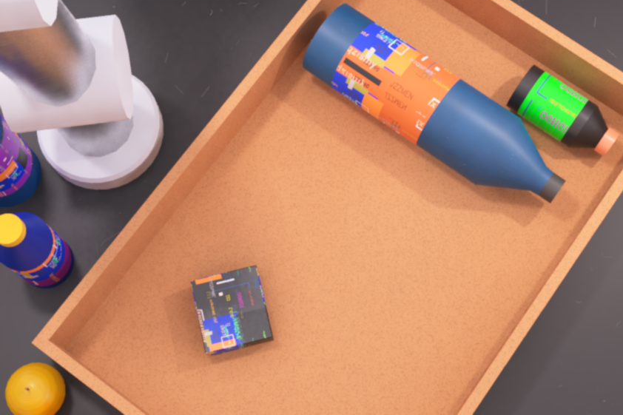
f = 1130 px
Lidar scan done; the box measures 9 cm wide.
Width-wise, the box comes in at 9 cm.
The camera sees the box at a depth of 149.8 cm.
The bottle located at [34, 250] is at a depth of 140.5 cm.
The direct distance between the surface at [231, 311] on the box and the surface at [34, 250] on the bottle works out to 26.9 cm.
